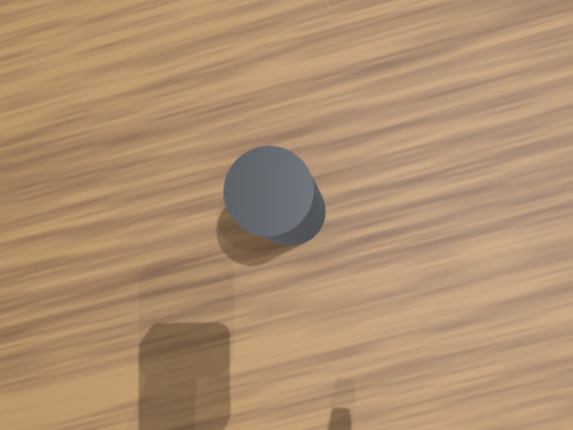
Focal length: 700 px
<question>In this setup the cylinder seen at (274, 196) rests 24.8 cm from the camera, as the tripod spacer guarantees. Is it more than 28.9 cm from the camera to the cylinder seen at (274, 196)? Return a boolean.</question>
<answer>False</answer>
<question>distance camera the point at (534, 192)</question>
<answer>31.8 cm.</answer>
